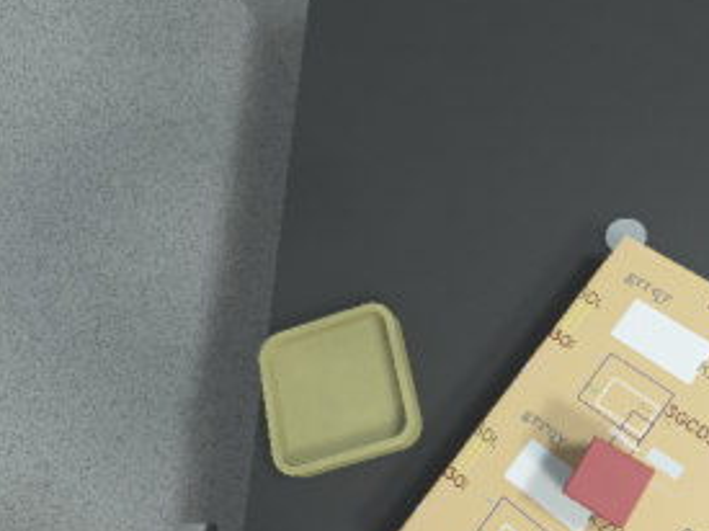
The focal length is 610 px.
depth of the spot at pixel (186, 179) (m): 0.843
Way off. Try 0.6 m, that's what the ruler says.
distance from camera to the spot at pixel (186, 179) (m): 0.6
